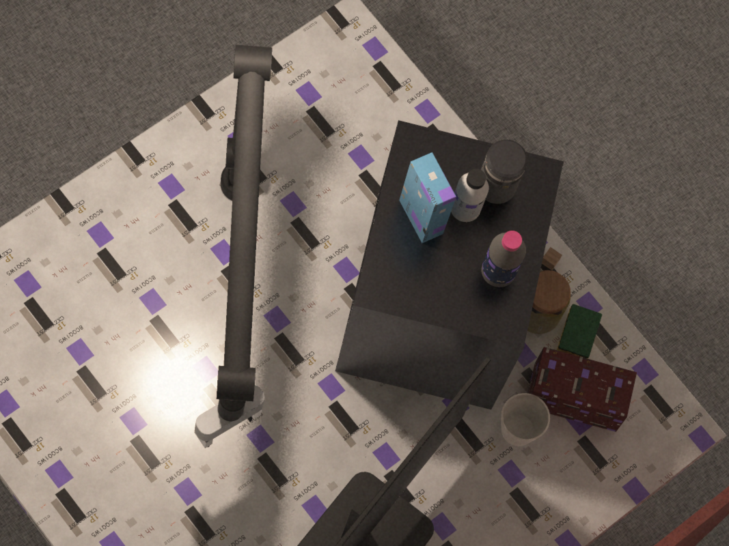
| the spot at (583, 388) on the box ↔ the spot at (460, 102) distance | 1.11 m. |
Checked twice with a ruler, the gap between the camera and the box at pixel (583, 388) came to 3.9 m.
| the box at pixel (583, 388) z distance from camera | 3.9 m. |
